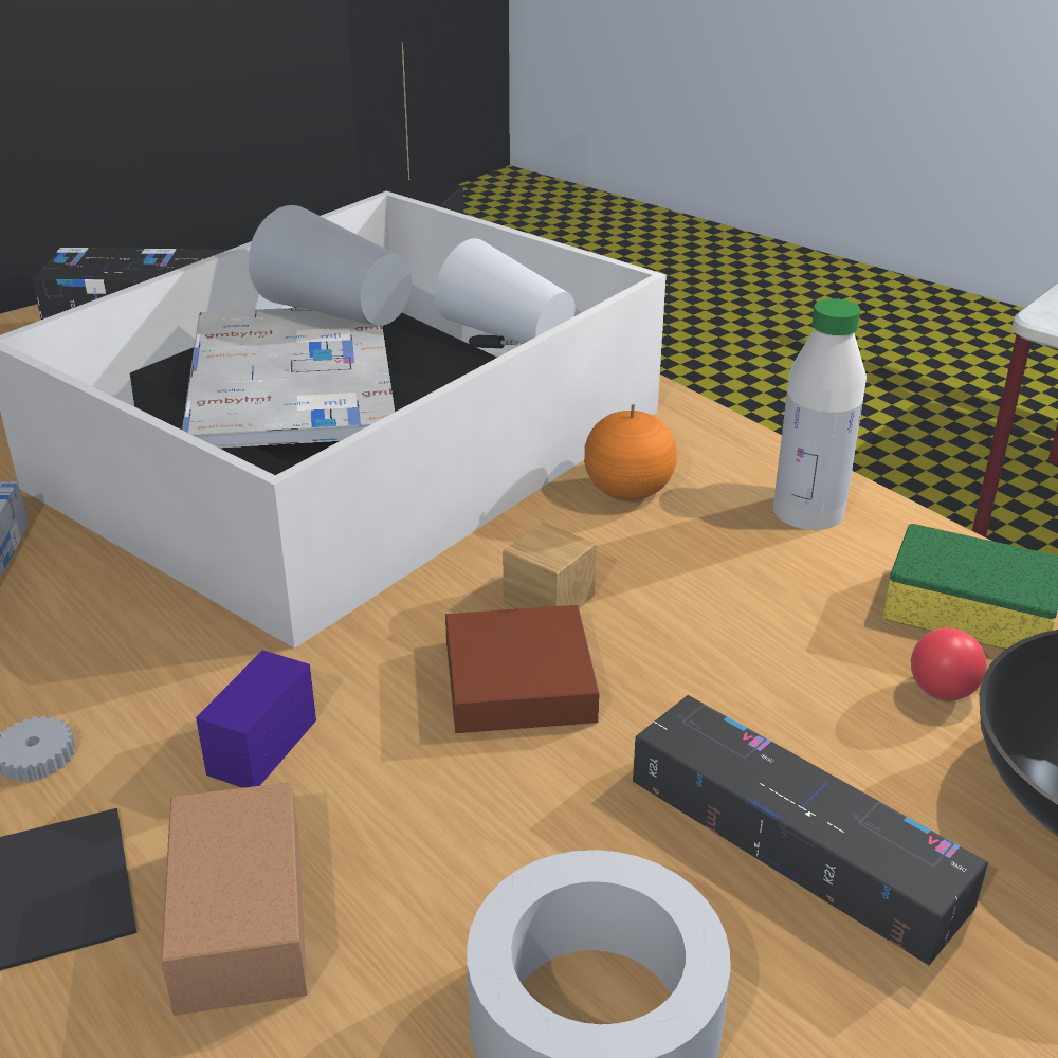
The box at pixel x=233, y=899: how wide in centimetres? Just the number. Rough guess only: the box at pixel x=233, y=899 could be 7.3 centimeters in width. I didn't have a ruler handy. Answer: 6.2
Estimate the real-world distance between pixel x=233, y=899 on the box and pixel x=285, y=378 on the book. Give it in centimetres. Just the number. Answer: 42.4
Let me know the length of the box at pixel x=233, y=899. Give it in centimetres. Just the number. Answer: 10.7
